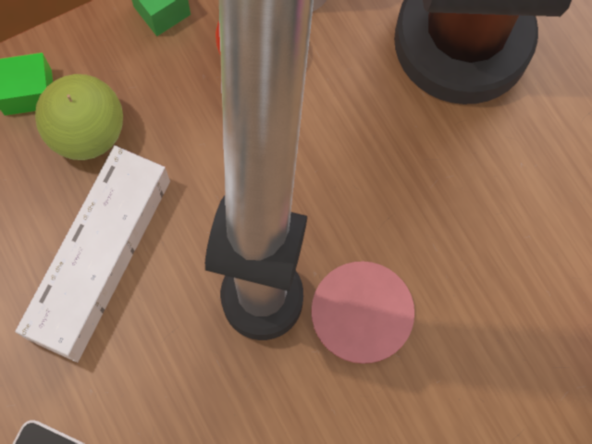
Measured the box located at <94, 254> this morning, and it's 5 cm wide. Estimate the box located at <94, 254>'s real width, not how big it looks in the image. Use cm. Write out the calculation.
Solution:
True size ≈ 5.0 cm (your figure)
Answer: 5.0 cm
